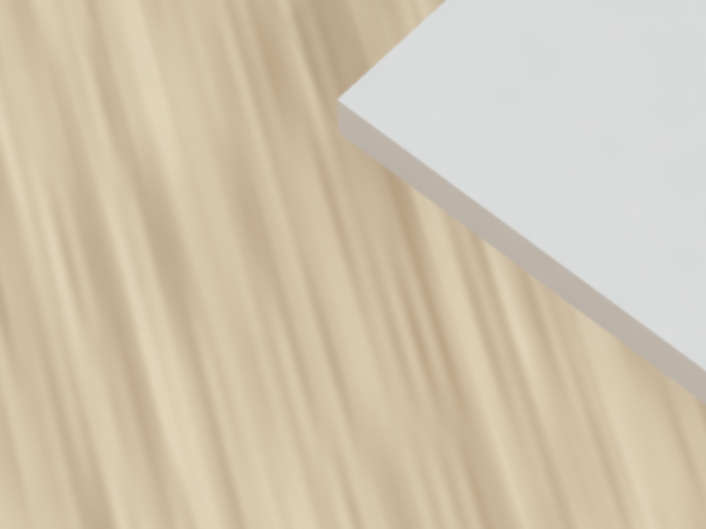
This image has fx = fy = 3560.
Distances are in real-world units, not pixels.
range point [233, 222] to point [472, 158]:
3.5 cm
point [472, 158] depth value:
49.3 cm
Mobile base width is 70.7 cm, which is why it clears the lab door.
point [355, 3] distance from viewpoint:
51.8 cm
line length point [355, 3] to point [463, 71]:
2.5 cm
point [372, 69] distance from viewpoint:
50.2 cm
